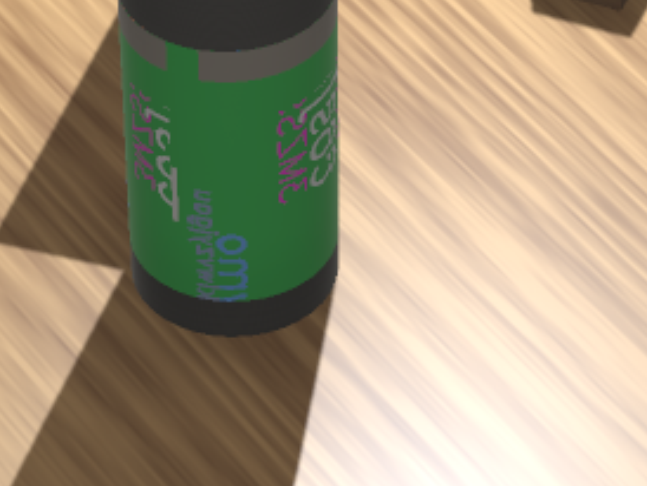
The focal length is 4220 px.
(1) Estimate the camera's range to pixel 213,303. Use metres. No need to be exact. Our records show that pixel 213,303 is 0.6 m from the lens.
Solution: 0.6 m
